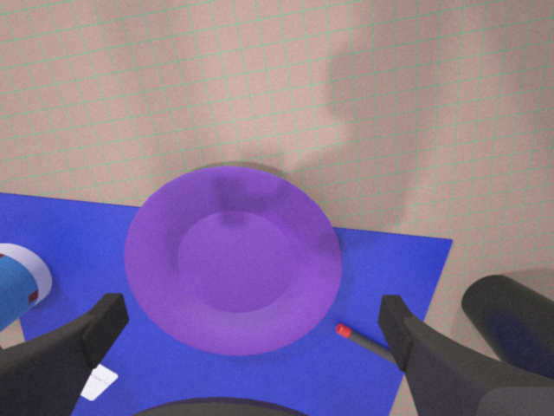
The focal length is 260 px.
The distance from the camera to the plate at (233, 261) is 237 mm.
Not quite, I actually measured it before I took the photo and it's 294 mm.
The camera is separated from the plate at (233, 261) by 294 mm.
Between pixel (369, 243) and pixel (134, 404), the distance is 396 mm.
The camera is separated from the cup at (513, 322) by 253 mm.
